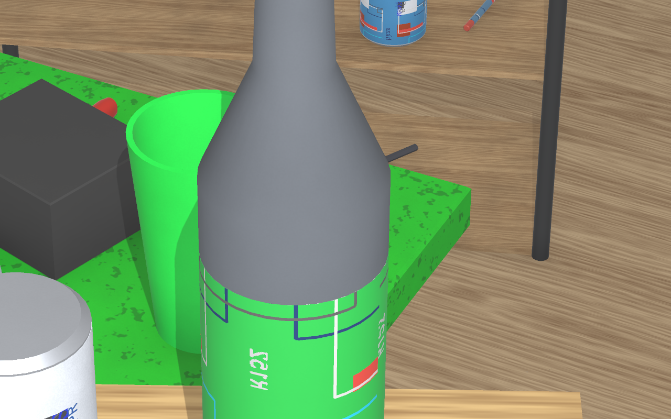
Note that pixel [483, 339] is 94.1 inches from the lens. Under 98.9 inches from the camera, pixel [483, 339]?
yes
